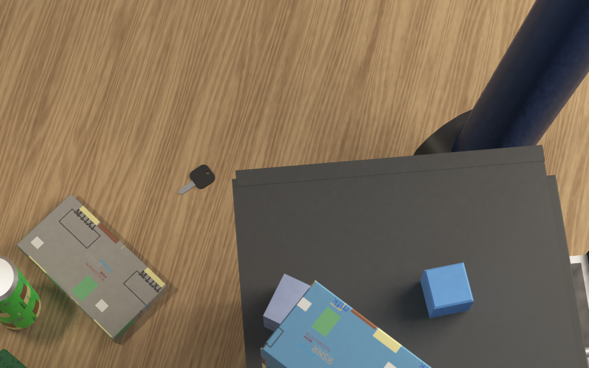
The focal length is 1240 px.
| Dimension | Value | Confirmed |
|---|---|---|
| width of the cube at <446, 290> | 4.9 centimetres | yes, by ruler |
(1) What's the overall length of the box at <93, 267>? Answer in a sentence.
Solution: The span of the box at <93, 267> along its longest direction is 22.2 centimetres.
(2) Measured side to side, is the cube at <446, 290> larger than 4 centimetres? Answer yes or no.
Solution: Yes.
